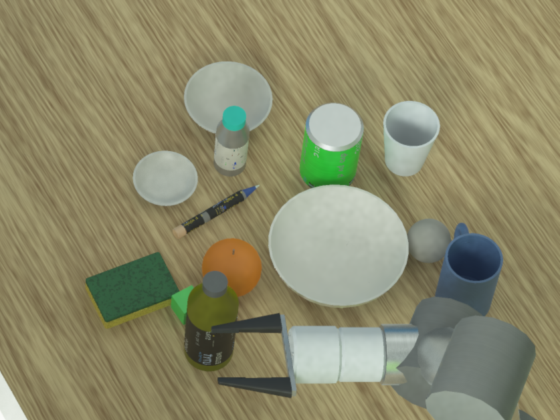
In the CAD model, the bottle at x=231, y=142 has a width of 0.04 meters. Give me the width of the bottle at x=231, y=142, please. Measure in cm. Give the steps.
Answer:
Physical size = 4.0 cm (given)
Answer: 4.0 cm
